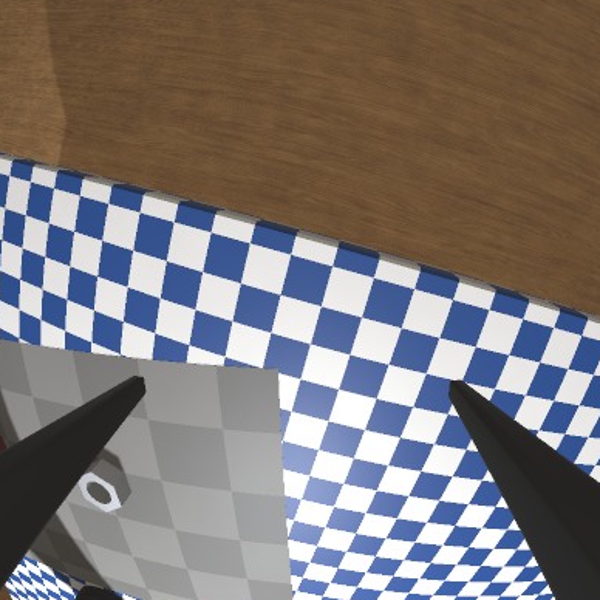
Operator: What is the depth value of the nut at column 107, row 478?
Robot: Around 28.6 cm
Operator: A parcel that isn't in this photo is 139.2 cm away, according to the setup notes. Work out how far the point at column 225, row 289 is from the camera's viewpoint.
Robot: Around 25 cm
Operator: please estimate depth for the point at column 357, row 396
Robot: Around 25.8 cm
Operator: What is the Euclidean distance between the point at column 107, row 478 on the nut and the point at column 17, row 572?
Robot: Around 37.7 cm
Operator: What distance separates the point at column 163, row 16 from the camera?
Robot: Around 88.6 cm
